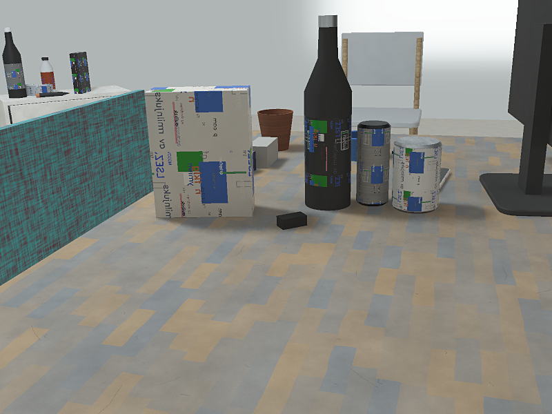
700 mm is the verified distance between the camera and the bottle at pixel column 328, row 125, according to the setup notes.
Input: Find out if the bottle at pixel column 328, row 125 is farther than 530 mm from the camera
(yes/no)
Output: Yes.
